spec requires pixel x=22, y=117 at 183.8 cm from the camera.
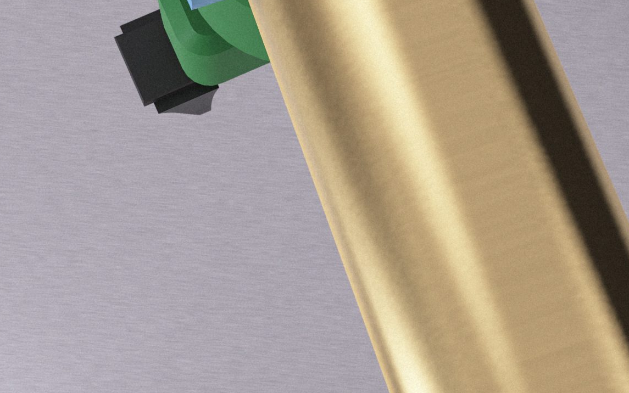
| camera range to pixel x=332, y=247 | 191.3 cm. |
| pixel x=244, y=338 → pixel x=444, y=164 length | 157.2 cm. |
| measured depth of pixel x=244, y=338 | 189.2 cm. |
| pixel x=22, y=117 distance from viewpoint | 194.7 cm. |
